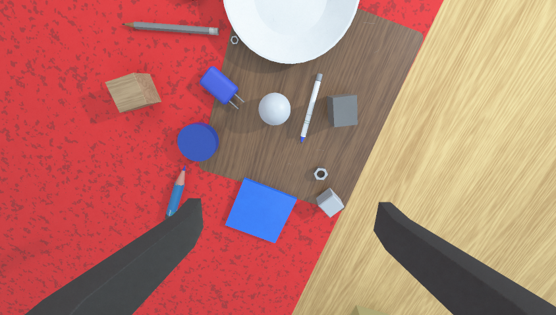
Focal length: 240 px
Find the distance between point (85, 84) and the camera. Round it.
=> 35 centimeters
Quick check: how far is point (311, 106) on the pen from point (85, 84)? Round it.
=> 33 centimeters
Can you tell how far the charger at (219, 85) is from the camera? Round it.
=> 33 centimeters
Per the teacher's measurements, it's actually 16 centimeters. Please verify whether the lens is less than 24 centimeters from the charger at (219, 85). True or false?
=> true
